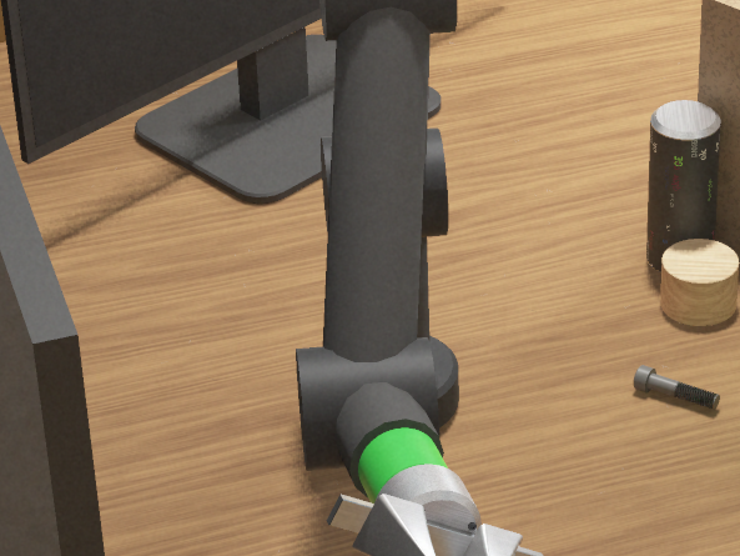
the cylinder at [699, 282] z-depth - 6.5 ft
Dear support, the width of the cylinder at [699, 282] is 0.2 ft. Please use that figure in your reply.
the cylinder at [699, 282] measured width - 0.2 ft
